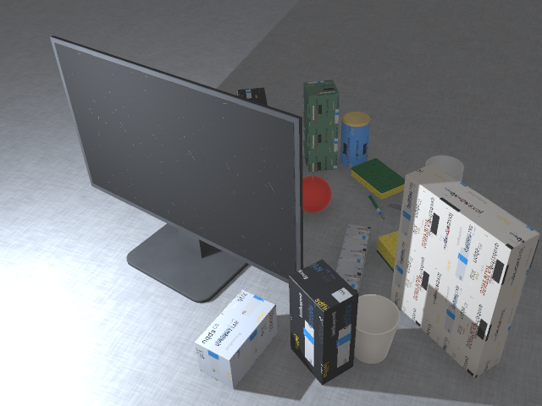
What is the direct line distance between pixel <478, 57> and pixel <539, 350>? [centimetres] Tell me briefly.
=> ~115.3cm
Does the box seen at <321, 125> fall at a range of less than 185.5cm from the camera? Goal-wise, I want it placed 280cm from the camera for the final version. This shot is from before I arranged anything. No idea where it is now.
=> Yes
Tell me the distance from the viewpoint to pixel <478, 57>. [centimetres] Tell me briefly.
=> It's about 188.8cm away.
